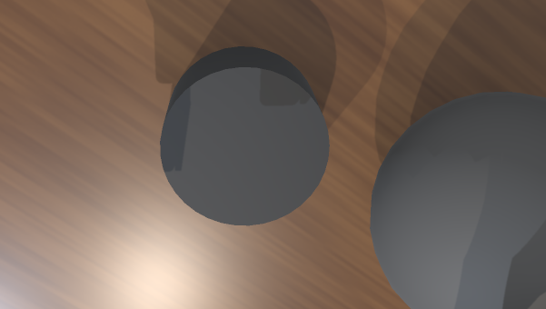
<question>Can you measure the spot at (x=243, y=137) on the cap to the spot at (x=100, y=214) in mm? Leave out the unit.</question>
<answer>61</answer>
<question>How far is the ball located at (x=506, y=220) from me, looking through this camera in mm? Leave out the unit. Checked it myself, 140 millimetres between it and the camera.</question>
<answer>140</answer>
